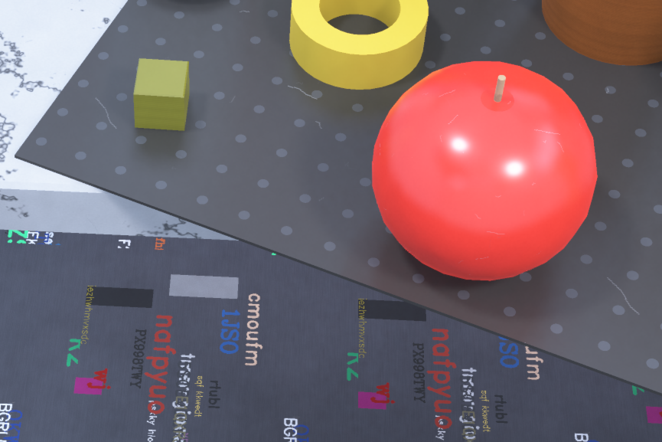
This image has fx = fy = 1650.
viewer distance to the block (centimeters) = 62
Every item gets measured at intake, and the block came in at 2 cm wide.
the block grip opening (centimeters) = 2
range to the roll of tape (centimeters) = 61.7
